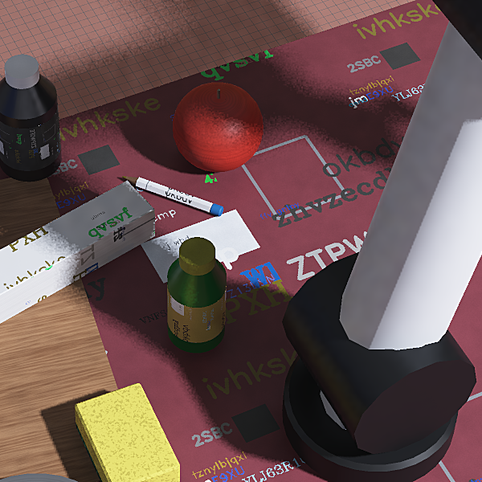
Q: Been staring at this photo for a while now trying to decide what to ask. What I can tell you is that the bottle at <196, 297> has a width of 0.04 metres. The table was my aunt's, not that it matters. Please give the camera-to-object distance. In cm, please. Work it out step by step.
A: Physical span ≈ 4.0 cm (as stated)
Edge pixels: (167, 295), (226, 295)
Span in pixels = 226 - 167 = 59 px
Focal length ≈ 1740 px
Distance = focal length × physical span / span in pixels = 1740 × 4.0 / 59 = 118.0 cm
